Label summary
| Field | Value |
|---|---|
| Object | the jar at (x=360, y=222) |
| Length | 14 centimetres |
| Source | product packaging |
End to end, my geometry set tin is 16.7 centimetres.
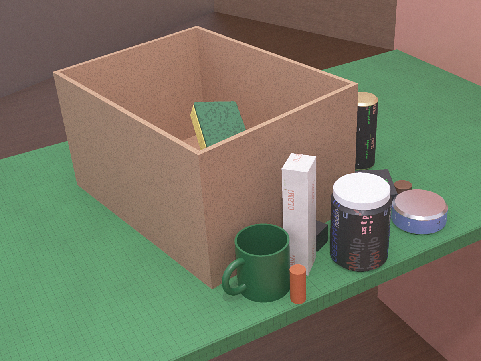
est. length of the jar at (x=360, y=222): 14 centimetres
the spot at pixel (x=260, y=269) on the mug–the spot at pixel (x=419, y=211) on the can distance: 28.8 centimetres
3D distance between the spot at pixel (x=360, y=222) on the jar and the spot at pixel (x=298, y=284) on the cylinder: 12 centimetres
